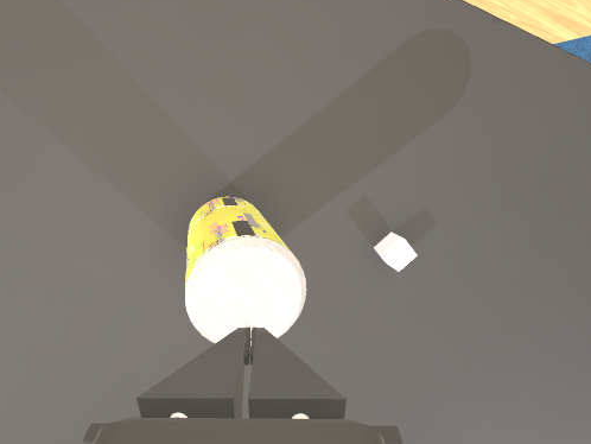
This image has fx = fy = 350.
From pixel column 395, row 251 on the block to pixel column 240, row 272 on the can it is 7.2 inches.
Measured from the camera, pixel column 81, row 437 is 12 inches away.
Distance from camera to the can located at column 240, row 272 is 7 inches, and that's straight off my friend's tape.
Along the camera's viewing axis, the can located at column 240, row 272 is 7 inches out.
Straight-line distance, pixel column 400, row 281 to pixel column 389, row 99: 6.8 inches.
